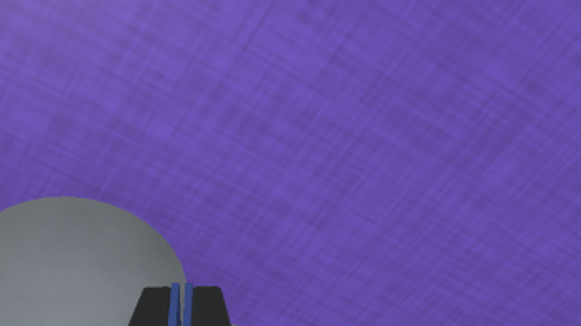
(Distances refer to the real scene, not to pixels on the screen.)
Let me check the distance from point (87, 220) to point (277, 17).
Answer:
77 mm
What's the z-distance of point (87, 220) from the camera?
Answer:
199 mm
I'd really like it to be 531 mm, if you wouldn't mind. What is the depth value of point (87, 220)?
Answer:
199 mm
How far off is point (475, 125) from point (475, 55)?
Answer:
21 mm
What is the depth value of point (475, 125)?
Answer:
211 mm
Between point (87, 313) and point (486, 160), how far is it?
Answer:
123 mm
